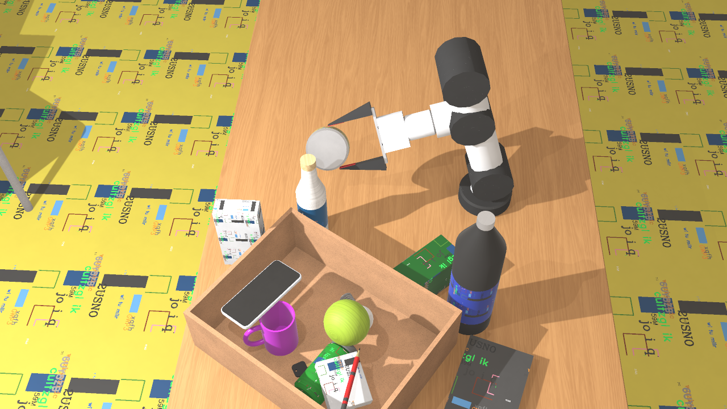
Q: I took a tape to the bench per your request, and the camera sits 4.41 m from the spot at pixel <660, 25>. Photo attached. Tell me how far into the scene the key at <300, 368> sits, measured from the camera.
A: approx. 1.96 m
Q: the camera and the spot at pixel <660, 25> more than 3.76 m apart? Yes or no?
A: yes
